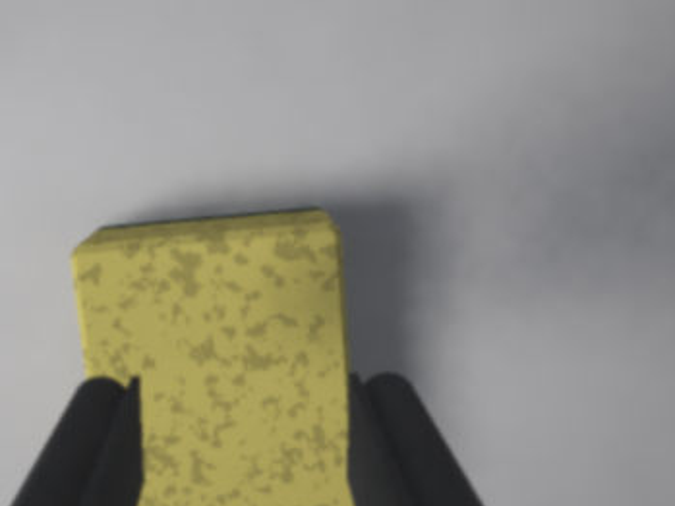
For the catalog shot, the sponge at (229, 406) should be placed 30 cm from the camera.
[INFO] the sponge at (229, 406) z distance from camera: 16.5 cm
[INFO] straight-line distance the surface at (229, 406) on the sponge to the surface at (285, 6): 11.2 cm
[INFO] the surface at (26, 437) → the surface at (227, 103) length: 12.2 cm
